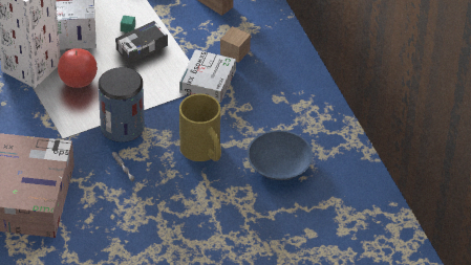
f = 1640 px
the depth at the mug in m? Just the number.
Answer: 2.64
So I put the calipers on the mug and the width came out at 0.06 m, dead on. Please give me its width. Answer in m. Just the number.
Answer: 0.06
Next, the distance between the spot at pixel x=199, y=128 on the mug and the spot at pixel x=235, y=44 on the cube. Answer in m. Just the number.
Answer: 0.23
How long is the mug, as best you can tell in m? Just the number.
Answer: 0.1
